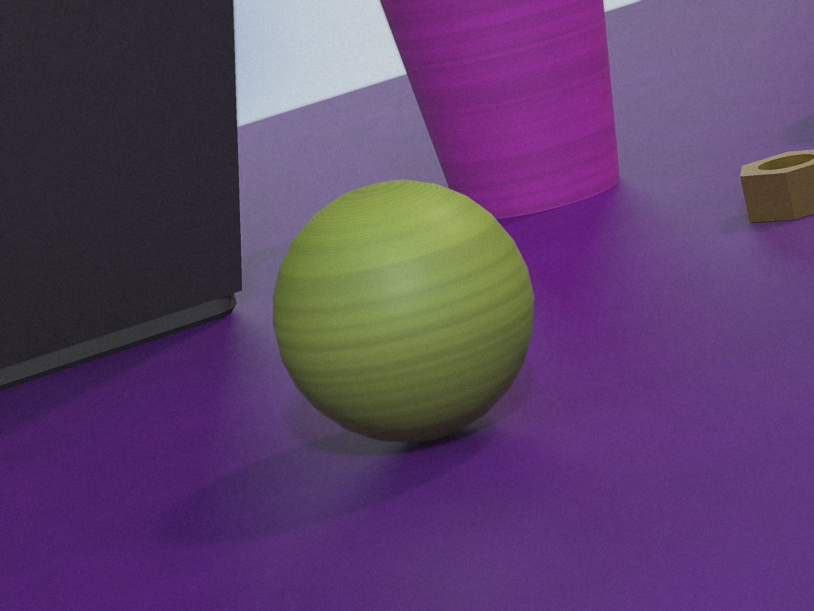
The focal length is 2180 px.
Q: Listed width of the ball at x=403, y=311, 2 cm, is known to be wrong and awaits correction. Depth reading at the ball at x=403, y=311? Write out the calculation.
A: Actual size ≈ 5.5 cm
Opposite edges: (273, 311), (533, 311)
Apparent size = 533 - 273 = 260 px
Depth = focal length * actual size / apparent size = 2180 * 5.5 / 260 = 46.1 cm
